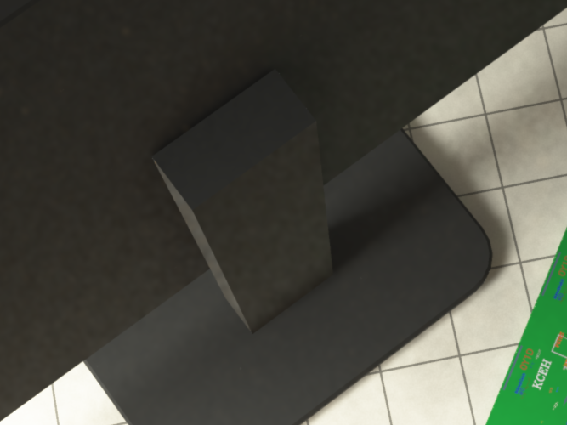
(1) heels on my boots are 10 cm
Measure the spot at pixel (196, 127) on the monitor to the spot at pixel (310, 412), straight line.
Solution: ~28.2 cm
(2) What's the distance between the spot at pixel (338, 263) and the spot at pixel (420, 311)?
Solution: ~5.2 cm
